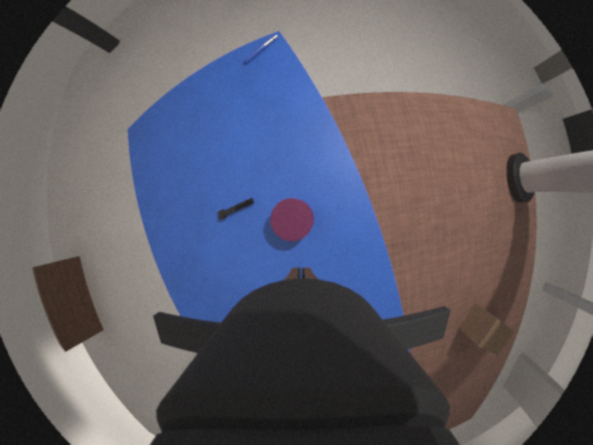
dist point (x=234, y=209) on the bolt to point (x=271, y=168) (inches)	3
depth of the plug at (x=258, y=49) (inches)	9
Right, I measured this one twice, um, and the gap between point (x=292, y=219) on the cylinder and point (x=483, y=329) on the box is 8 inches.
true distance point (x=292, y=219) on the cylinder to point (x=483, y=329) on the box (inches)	8
